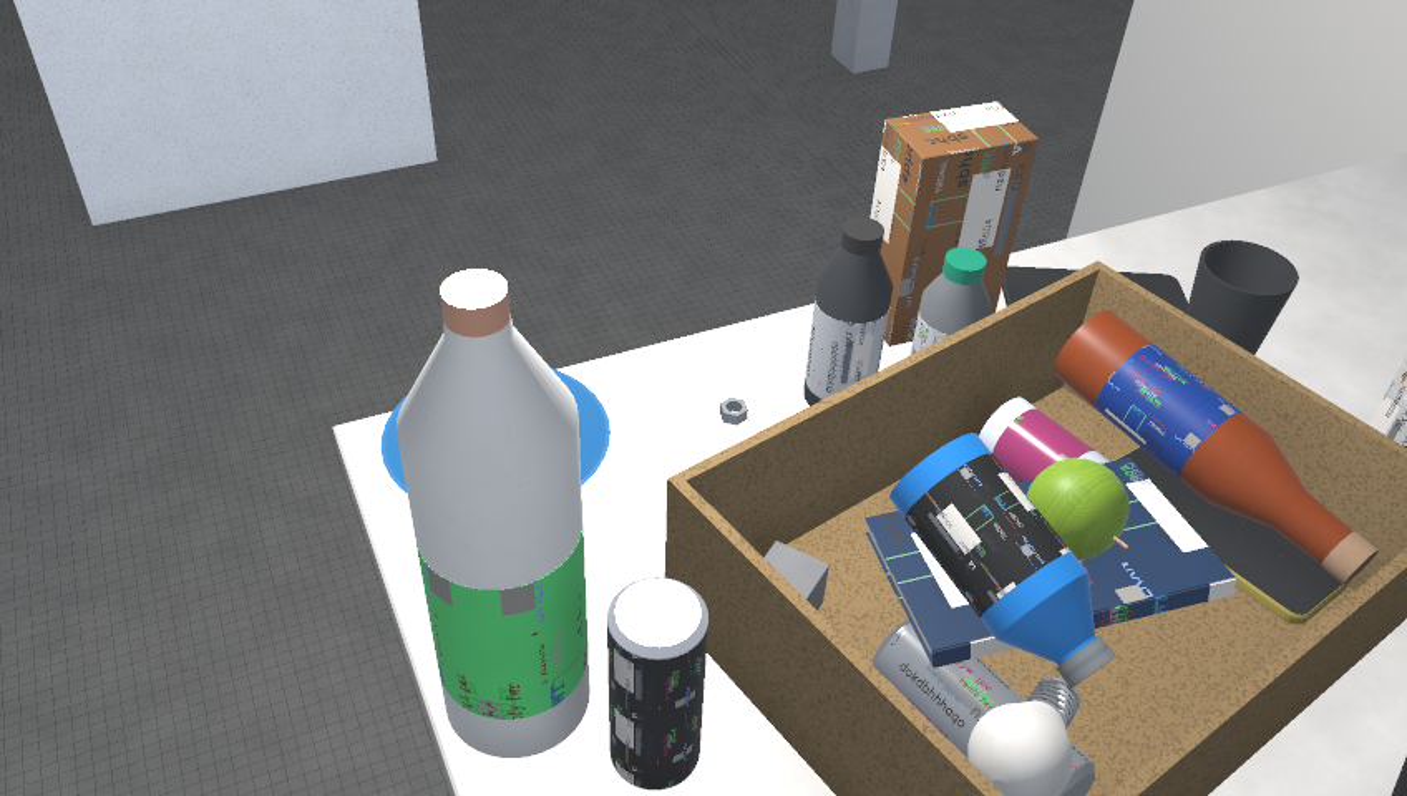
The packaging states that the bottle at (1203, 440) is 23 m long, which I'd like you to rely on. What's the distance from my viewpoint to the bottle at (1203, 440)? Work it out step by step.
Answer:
23 m can't be right, so I'll go by the picture.
Physical span ≈ 23.3 cm
Endpoints: (1070, 336), (1364, 566)
Apparent span = √((1364 − 1070)² + (566 − 336)²) = 373 px
Focal length ≈ 1210 px
Depth = focal length × physical span ÷ apparent span = 1210 × 23.3 ÷ 373 = 75.6 cm
